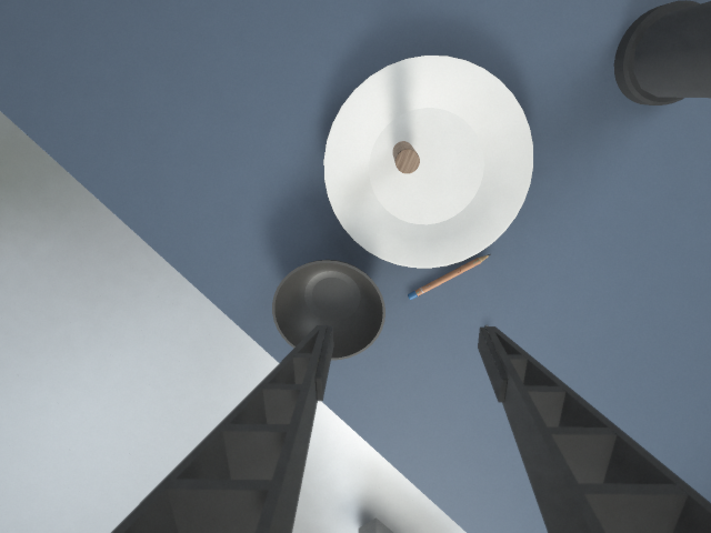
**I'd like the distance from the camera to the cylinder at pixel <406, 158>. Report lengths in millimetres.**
I'd estimate 374 millimetres.

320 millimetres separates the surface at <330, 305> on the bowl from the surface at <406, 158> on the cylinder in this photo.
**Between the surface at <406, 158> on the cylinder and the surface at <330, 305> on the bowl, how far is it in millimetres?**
Straight line: 320 millimetres.

